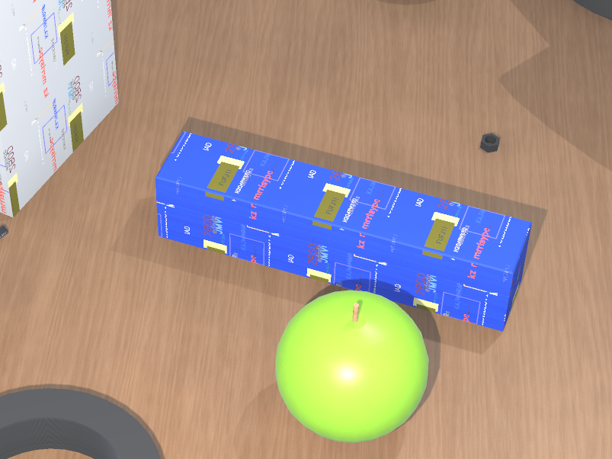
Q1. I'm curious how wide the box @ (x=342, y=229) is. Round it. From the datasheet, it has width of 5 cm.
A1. 5 cm.

